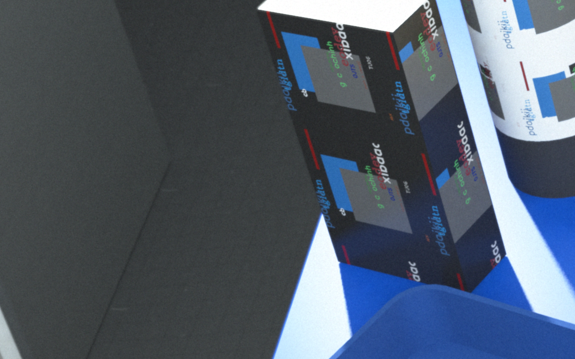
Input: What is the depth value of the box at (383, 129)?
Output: 129 cm.
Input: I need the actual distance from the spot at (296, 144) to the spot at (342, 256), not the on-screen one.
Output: 162 cm.
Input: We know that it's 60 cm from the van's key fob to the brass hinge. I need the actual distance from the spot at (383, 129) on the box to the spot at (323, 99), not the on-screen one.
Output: 4 cm.
